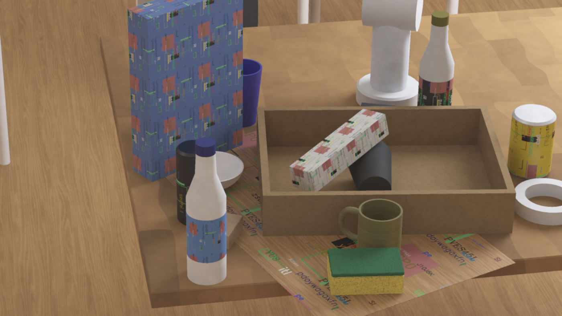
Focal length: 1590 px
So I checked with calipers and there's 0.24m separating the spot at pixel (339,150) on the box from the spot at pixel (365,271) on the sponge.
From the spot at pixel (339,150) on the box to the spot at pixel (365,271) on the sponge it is 0.24m.
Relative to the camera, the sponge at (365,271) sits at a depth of 2.19m.
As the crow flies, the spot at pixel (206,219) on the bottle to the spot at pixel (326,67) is 0.73m.
